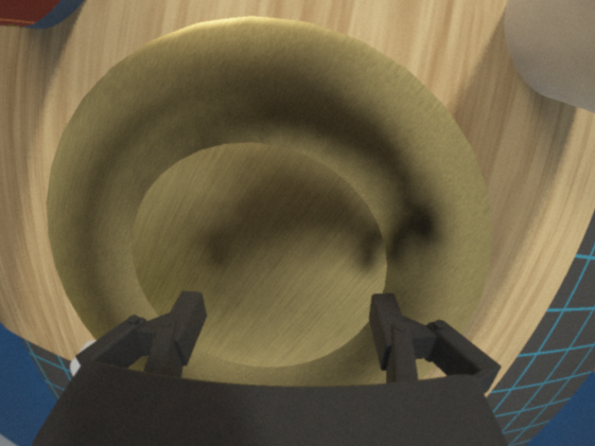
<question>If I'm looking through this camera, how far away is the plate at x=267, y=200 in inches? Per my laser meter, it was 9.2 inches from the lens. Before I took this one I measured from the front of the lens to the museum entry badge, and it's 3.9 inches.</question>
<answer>9.2</answer>
